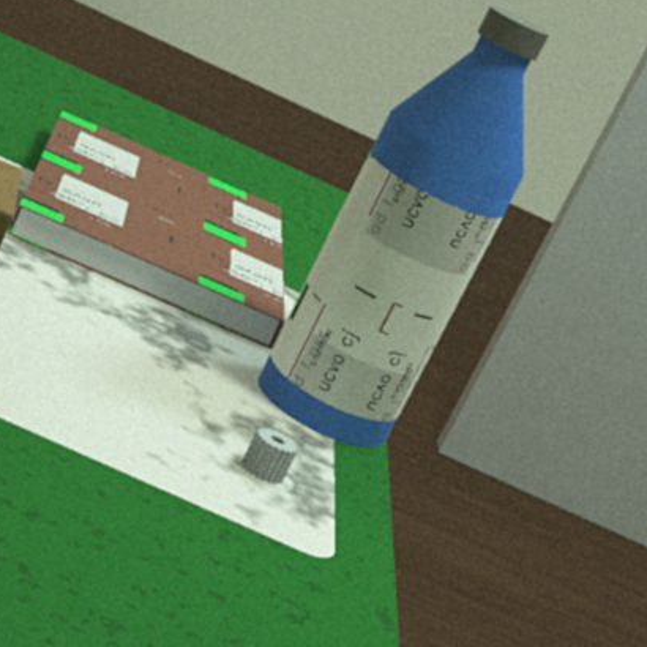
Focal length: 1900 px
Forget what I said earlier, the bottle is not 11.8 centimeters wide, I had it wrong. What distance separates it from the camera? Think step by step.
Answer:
Physical span ≈ 6.7 cm
Edges: (350, 190), (480, 255)
Span in the image = √((480 - 350)² + (255 - 190)²) = 145 px
Depth = focal length × physical span / span in the image = 1900 × 6.7 / 145 = 87.8 cm
